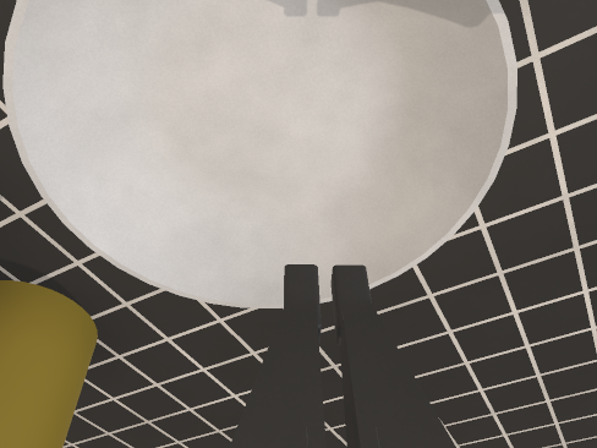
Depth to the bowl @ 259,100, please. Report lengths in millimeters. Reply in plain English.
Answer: Measured from the camera, the bowl @ 259,100 is 202 mm away.
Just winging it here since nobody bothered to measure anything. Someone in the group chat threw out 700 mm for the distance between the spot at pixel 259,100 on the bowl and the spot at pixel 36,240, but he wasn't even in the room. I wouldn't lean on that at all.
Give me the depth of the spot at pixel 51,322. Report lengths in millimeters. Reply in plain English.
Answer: The spot at pixel 51,322 sits 268 mm from the camera.
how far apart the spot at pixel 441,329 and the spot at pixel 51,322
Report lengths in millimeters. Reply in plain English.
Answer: A straight line from the spot at pixel 441,329 to the spot at pixel 51,322 would be 228 mm long.
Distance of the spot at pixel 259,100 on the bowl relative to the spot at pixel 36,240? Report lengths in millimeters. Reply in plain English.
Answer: Straight-line distance, the spot at pixel 259,100 on the bowl to the spot at pixel 36,240: 143 mm.
